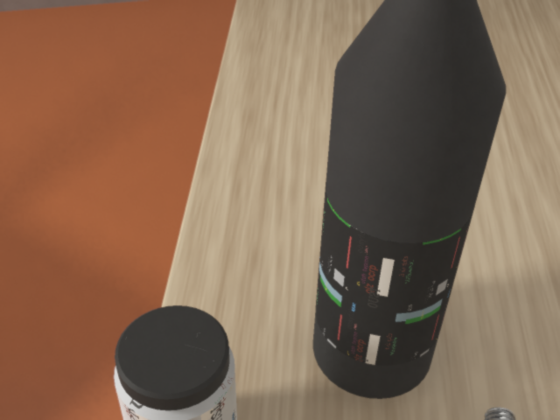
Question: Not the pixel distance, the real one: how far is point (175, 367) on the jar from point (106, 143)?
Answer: 172.4 cm

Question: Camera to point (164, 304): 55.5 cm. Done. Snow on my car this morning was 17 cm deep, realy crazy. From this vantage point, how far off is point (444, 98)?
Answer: 33.5 cm

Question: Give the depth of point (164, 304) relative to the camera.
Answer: 55.5 cm

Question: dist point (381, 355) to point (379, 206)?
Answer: 12.8 cm

